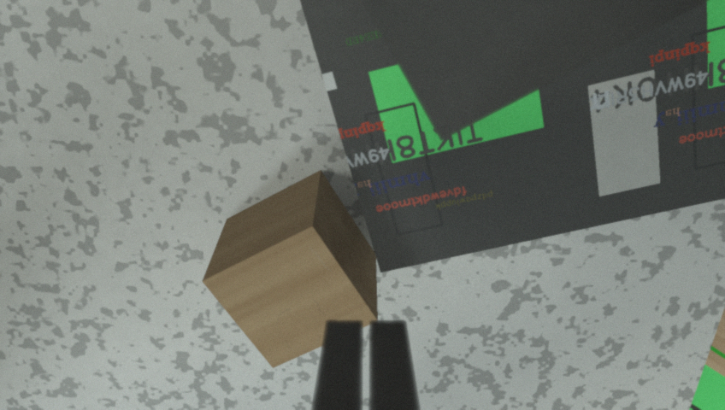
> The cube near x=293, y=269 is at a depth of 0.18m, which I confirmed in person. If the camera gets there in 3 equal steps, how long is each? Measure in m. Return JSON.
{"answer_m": 0.06}
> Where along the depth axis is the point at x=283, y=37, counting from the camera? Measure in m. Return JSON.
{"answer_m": 0.186}
